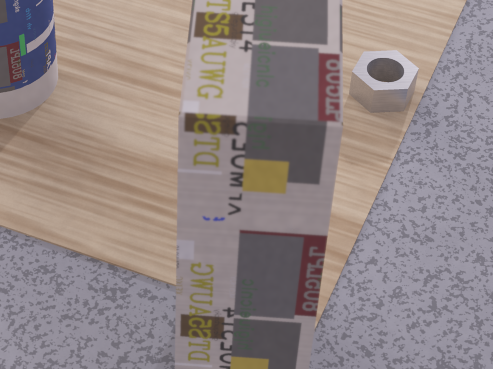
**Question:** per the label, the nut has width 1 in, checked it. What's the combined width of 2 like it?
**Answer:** 2 in.

